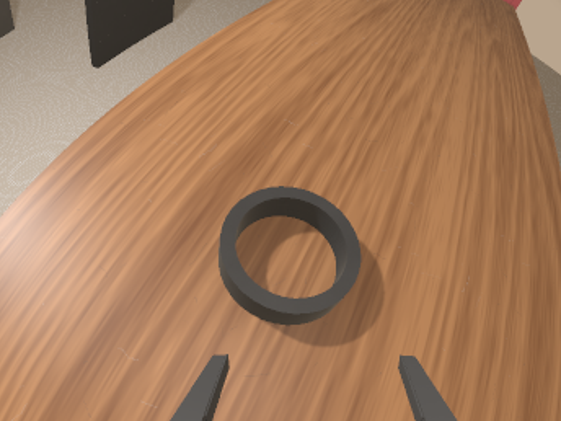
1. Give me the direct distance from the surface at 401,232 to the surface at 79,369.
about 26.4 centimeters
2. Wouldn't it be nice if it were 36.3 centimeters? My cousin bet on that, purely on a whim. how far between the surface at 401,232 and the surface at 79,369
about 26.4 centimeters
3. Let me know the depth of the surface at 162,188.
about 27.4 centimeters
